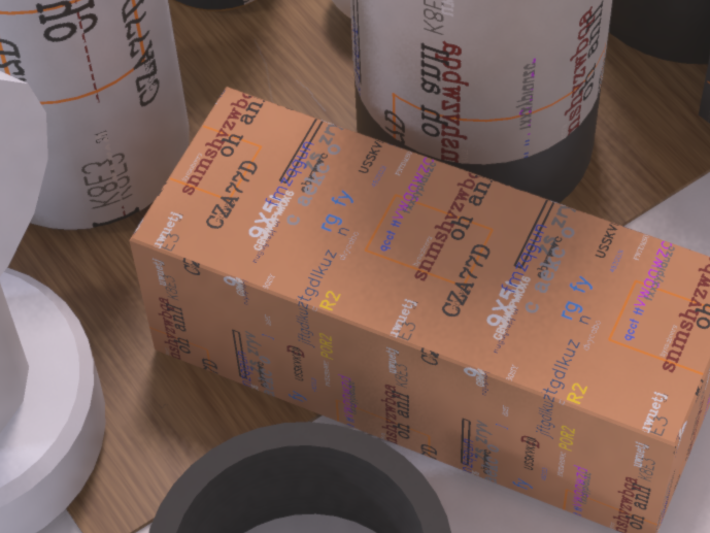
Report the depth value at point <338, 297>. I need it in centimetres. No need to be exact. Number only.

58

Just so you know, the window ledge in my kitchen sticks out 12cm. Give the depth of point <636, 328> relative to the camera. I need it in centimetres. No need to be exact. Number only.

57

